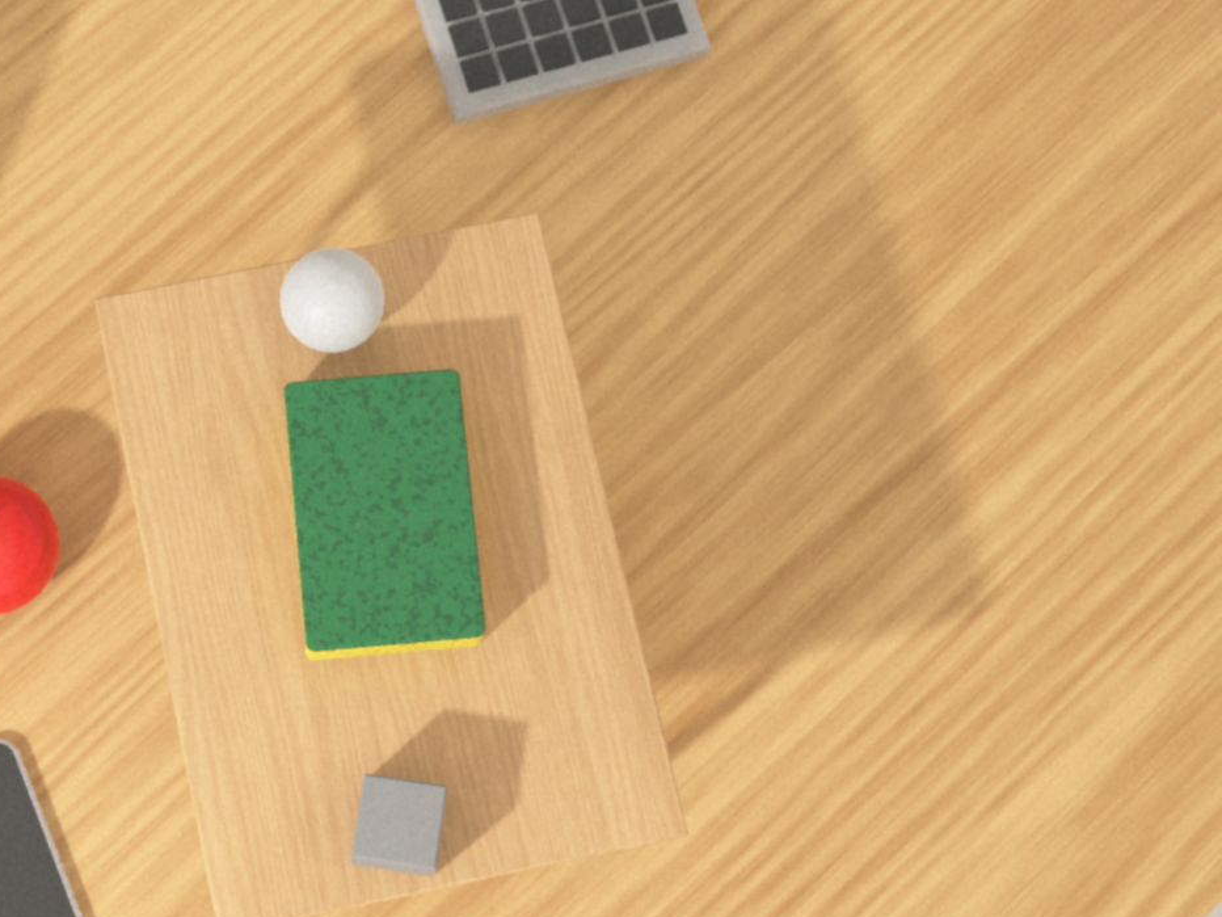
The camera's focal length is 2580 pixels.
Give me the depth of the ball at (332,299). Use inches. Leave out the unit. 40.8
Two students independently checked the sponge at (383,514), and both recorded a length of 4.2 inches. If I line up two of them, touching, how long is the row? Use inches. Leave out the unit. 8.4
